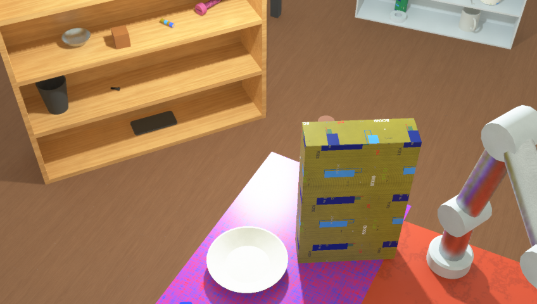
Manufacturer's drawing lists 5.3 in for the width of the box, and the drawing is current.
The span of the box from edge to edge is 5.3 in.
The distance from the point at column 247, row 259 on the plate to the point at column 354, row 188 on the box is 7.6 in.
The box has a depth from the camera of 31.1 in.
